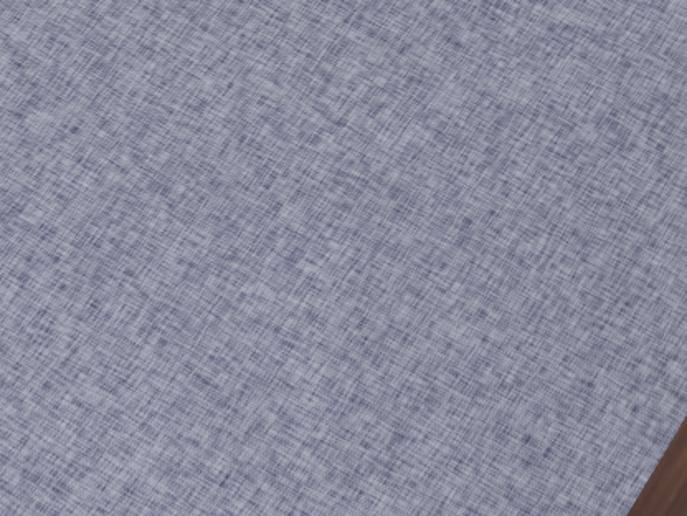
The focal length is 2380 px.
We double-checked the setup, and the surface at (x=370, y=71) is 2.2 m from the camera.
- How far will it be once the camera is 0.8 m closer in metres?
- 1.4 m
